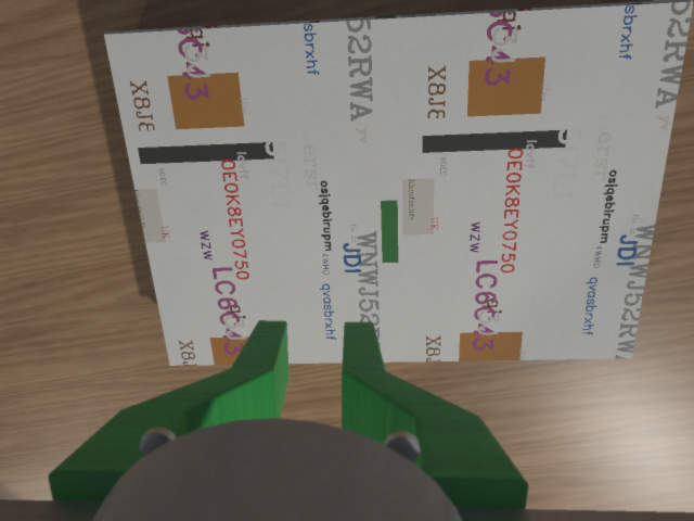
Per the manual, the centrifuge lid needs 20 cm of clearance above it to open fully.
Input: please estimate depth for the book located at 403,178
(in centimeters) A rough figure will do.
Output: 22 cm
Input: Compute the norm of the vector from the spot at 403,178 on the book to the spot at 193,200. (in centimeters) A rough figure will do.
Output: 9 cm
